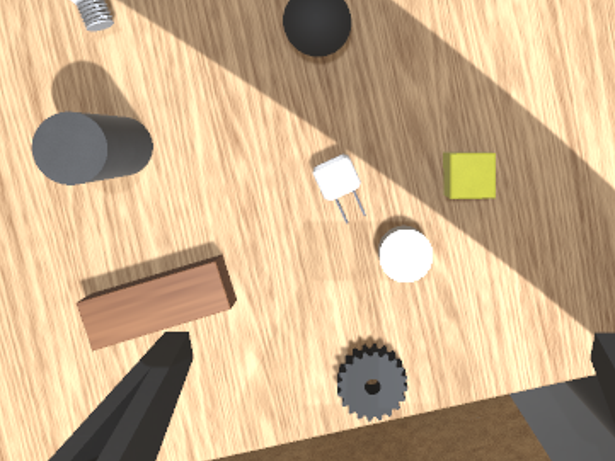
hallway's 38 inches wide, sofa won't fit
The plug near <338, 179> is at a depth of 15 inches.
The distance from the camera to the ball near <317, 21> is 13 inches.
